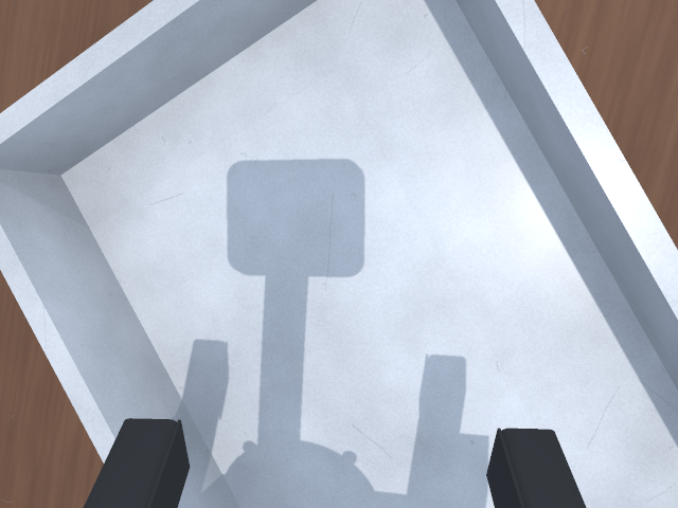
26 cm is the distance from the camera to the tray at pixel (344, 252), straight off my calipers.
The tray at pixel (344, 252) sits 26 cm from the camera.
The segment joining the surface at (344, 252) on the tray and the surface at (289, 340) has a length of 5 cm.
